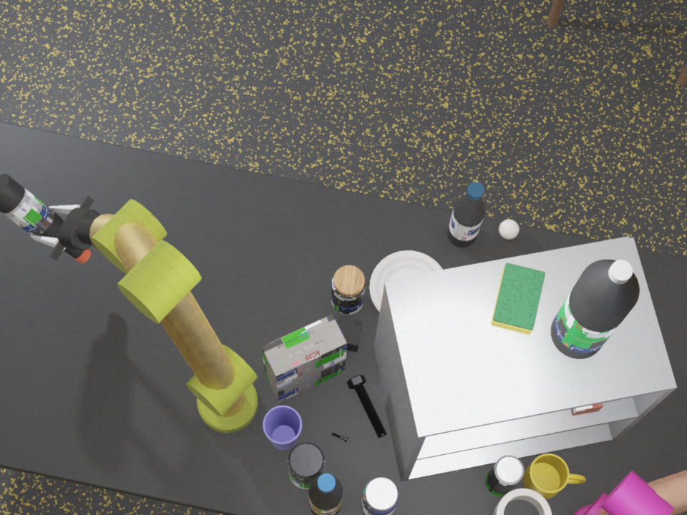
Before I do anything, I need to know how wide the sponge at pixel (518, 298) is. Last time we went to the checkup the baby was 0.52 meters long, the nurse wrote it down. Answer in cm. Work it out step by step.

Distance ≈ 203.9 cm
Edges: (497, 294), (538, 303)
Size in the image = √((538 - 497)² + (303 - 294)²) = 42 px
Focal length ≈ 1270 px
True size = distance · size in the image / focal length = 203.9 · 42 / 1270 = 6.7 cm
